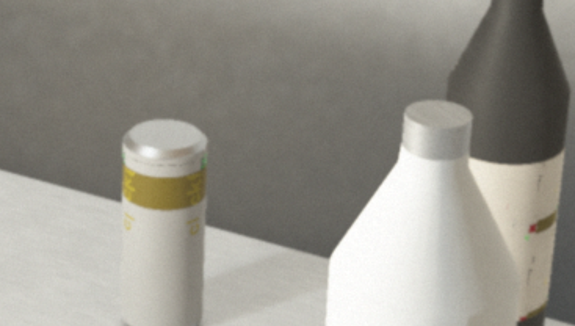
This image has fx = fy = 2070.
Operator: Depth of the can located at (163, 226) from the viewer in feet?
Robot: The depth is 4.3 ft.
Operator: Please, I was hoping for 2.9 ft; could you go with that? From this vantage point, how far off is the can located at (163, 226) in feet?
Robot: Looks like 4.3 ft.
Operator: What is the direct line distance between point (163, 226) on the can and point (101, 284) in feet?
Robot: It's about 0.4 ft.
